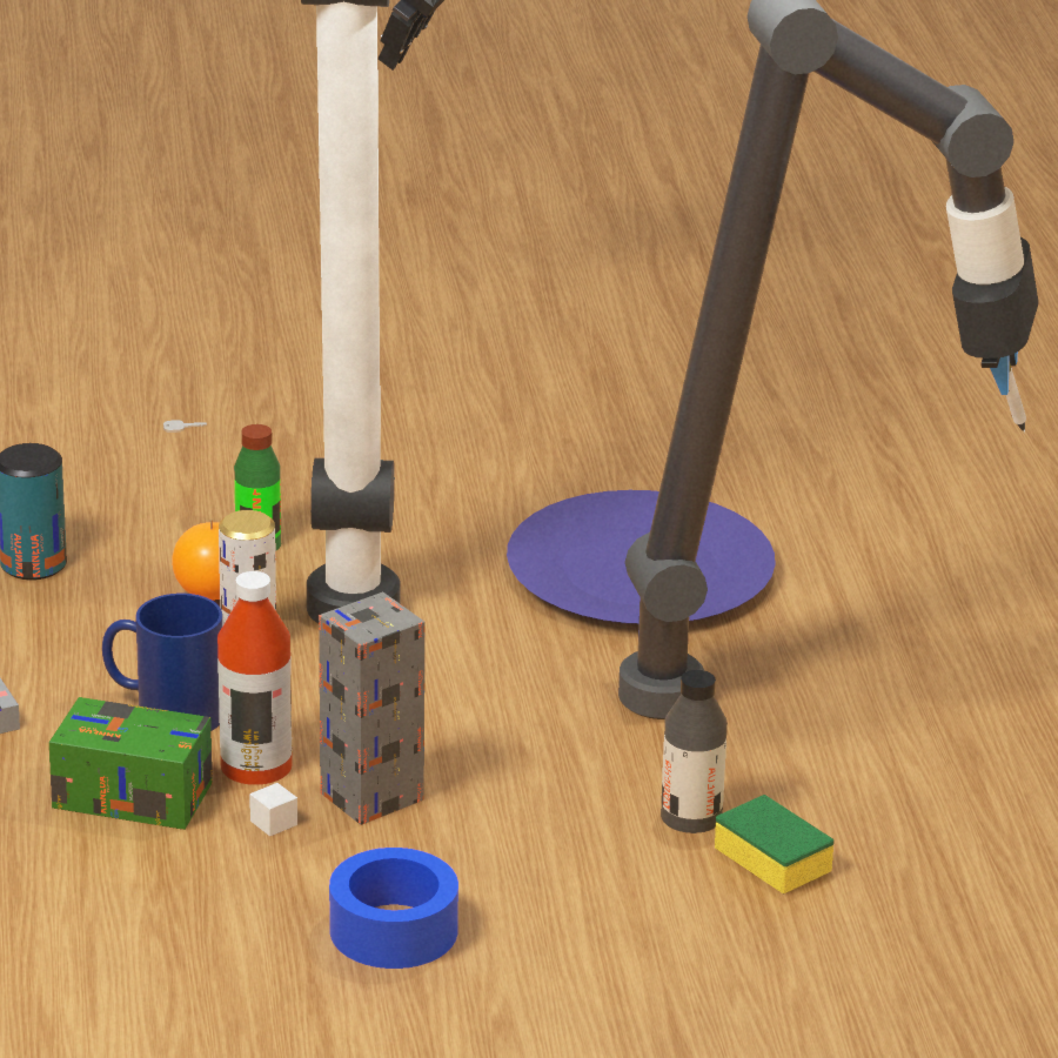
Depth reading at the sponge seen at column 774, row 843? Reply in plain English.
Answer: It's about 3.25 meters away.
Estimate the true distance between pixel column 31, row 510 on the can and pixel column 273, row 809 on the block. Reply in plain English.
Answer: Roughly 0.51 meters in a straight line.
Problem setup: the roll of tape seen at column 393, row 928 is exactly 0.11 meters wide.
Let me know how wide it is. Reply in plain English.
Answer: 0.11 meters
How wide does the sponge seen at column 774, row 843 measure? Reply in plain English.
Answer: 0.07 meters
